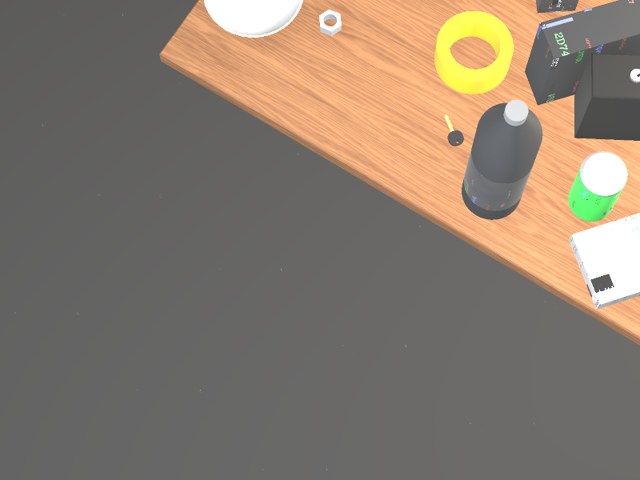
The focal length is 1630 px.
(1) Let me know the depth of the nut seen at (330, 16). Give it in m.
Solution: About 2.46 m
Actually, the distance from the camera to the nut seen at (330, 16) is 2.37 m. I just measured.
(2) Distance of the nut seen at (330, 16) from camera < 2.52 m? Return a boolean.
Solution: True
